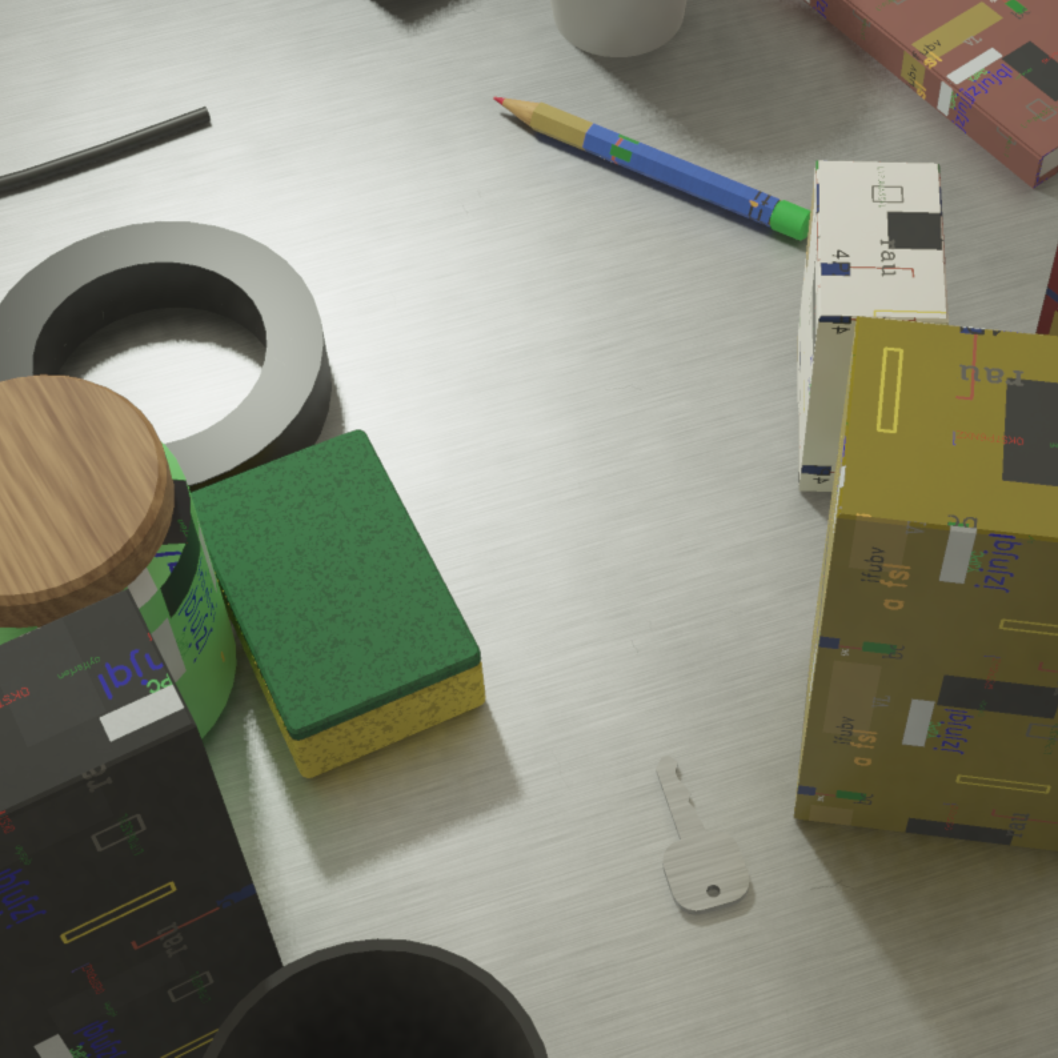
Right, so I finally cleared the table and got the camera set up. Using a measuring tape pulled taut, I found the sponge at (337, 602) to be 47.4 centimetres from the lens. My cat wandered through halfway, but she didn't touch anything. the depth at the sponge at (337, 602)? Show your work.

Depth = 47.4 cm (given)
So the depth is 47.4 cm.
